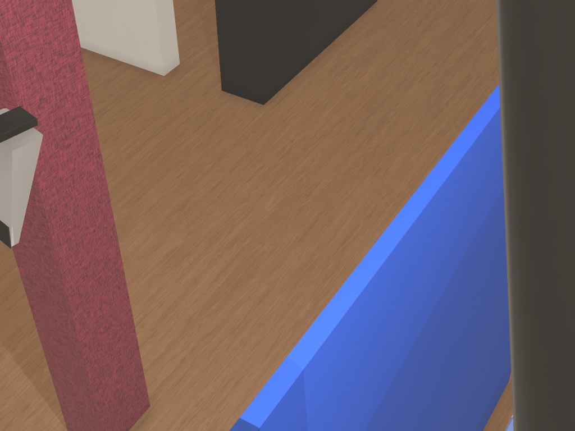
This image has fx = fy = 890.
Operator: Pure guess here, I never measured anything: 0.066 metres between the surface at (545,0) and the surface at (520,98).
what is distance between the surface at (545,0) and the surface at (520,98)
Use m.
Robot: 0.043
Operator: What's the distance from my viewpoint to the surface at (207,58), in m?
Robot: 3.135
